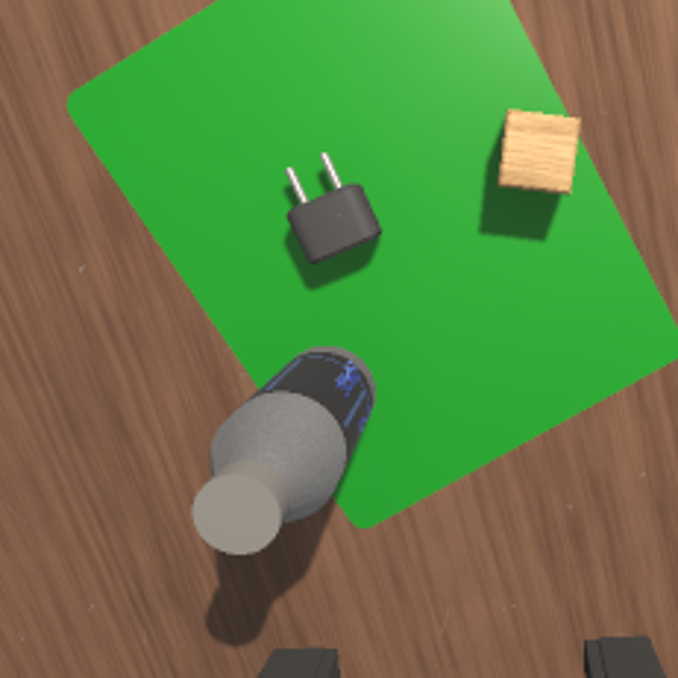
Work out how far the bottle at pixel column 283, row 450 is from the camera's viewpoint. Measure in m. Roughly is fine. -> 0.28 m
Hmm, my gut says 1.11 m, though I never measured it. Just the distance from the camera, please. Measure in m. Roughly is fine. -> 0.28 m
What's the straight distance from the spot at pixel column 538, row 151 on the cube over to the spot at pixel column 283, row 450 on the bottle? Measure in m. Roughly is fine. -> 0.18 m
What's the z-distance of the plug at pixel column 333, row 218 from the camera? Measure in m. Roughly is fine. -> 0.36 m
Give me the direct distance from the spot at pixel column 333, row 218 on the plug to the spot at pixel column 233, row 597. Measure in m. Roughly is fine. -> 0.24 m
